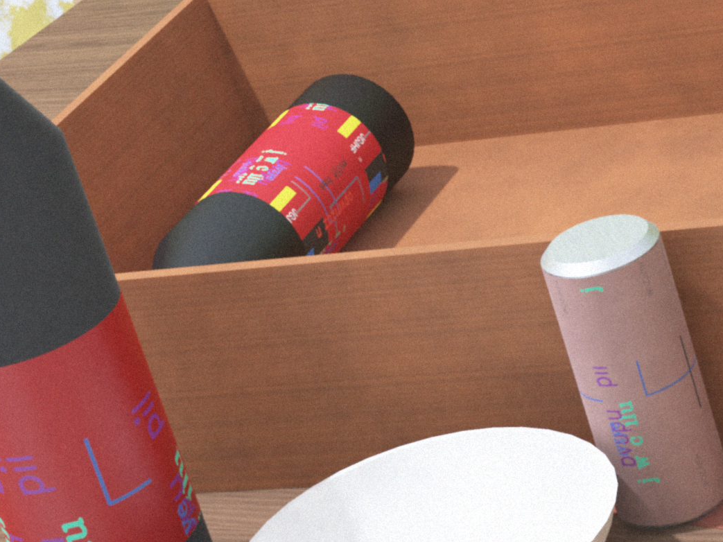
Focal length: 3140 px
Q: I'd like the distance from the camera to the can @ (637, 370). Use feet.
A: 4 feet
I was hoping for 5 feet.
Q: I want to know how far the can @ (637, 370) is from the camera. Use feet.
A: 4 feet
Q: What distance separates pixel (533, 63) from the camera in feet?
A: 6 feet
